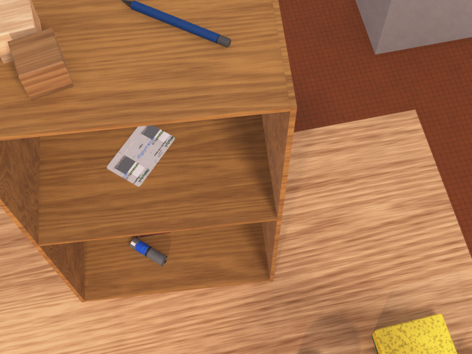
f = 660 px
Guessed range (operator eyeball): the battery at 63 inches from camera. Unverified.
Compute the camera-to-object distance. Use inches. About 43.1 inches
